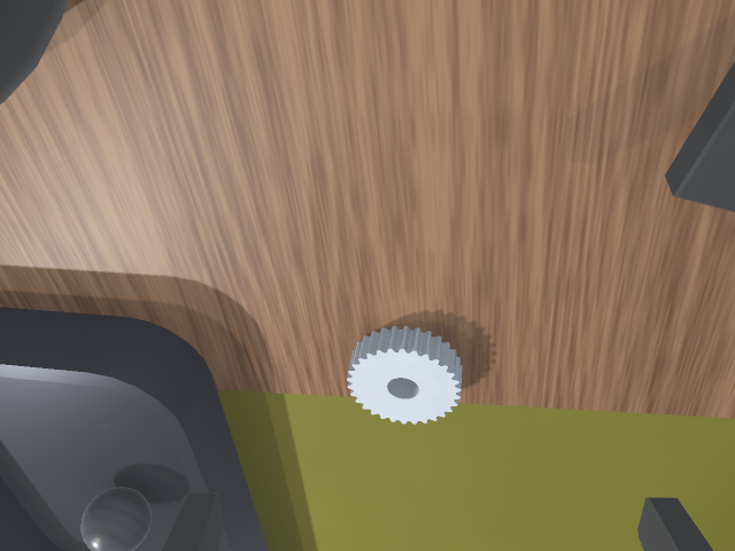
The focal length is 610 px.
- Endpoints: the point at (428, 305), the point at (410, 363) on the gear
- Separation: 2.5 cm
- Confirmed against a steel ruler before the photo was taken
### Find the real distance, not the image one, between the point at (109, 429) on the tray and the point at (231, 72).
23 cm.

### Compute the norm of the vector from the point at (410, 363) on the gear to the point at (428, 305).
2.5 cm.

